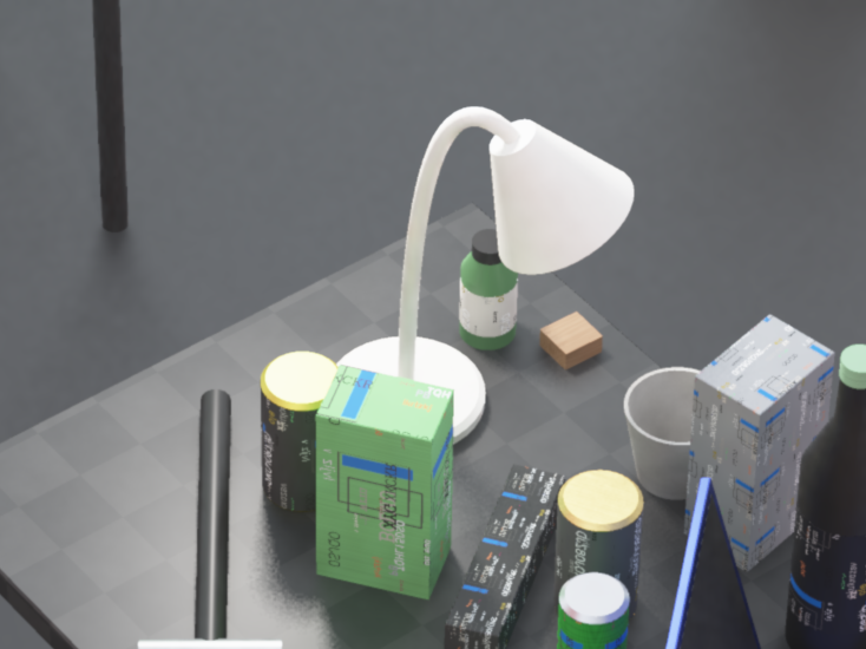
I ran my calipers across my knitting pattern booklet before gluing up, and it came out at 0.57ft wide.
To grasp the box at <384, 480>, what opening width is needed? 0.3ft
